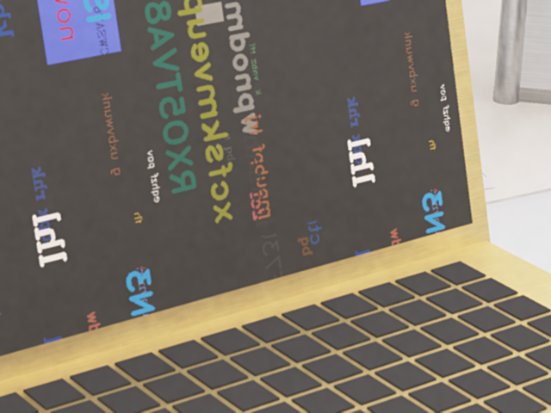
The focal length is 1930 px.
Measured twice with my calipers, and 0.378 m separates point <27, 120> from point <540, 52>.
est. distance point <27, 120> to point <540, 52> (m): 0.378
